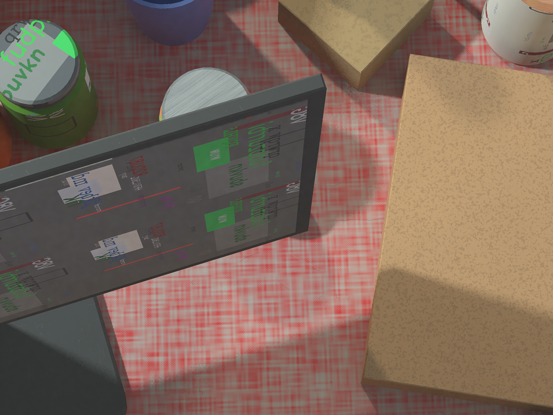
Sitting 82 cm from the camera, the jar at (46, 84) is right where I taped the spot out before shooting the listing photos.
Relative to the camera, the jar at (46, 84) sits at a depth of 82 cm.
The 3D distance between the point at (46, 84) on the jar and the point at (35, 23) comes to 3.3 cm.
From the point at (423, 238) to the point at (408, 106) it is 7.4 cm.
